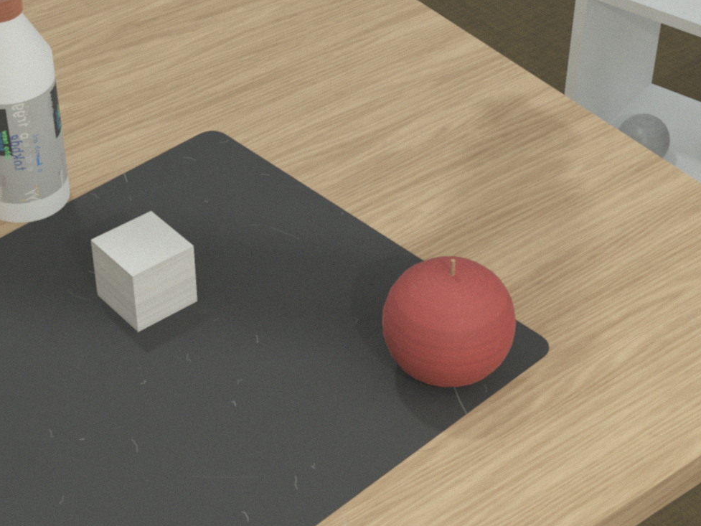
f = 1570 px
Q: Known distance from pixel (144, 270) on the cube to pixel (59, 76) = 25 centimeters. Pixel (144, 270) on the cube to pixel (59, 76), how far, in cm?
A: 25 centimeters.
